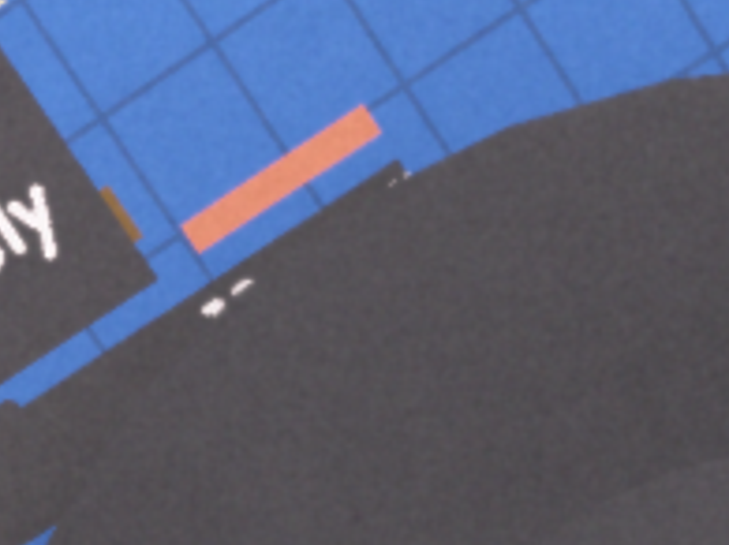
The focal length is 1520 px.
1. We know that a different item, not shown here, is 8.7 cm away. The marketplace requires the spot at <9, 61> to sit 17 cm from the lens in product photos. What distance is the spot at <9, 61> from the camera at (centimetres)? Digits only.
18.3
